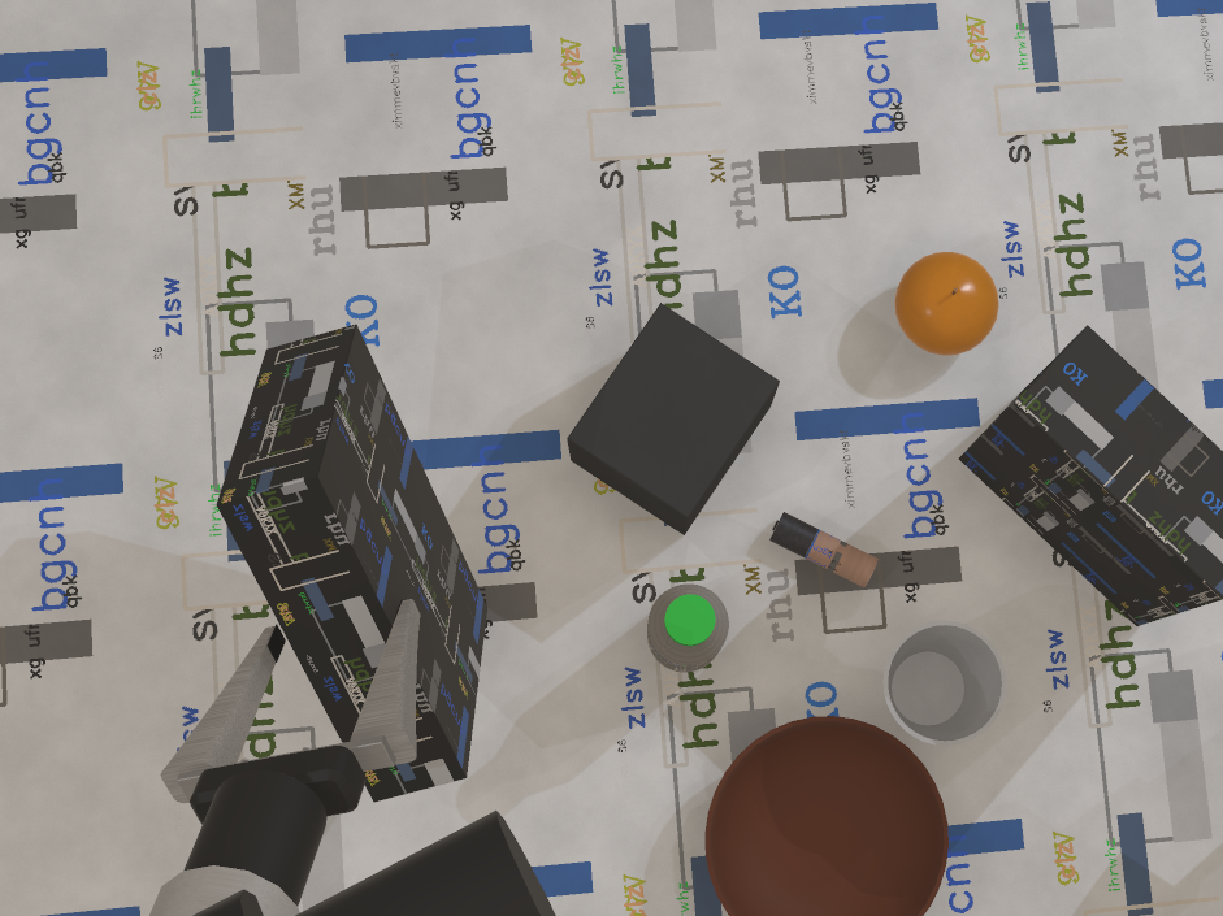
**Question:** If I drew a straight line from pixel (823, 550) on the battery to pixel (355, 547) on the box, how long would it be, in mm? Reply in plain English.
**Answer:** Looks like 351 mm.

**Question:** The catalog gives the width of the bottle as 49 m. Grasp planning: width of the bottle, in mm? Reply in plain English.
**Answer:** That 49 m doesn't fit this picture. I'd estimate 49 mm.

